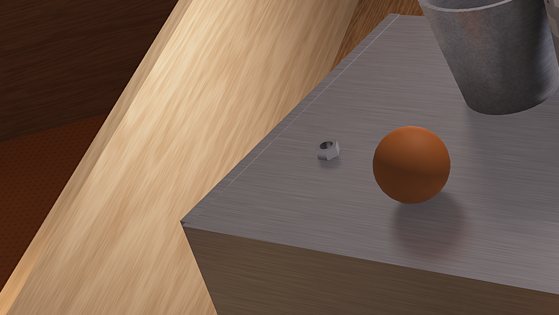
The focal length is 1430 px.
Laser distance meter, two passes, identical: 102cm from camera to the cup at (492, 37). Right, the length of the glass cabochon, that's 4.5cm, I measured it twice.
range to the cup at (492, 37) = 102cm
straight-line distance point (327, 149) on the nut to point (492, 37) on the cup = 15.3cm
